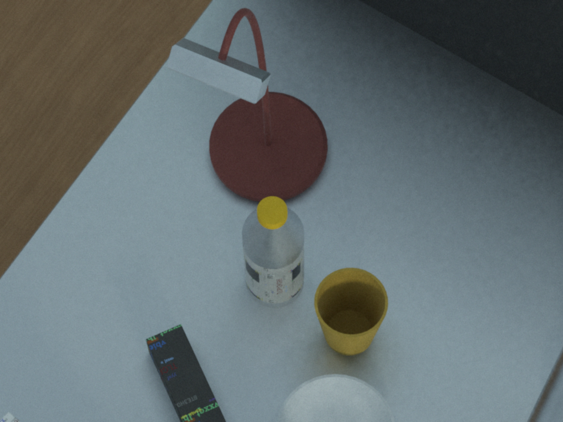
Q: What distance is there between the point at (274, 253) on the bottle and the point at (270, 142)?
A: Around 22cm.
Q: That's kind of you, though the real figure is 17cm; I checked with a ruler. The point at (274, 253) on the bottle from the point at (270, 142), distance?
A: 17cm.
